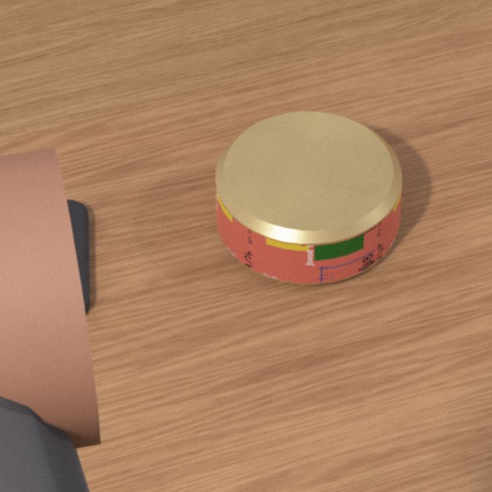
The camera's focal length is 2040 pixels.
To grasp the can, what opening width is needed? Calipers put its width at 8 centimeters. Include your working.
Physical span ≈ 8.0 cm (given)
No estimate is needed, so the answer is 8.0 cm.
